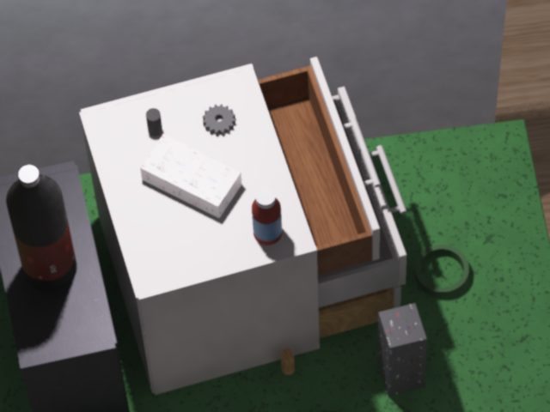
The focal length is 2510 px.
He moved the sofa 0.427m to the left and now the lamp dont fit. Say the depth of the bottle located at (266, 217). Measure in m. It's 3.94 m away.
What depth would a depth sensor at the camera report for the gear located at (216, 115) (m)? 4.13 m, roughly.
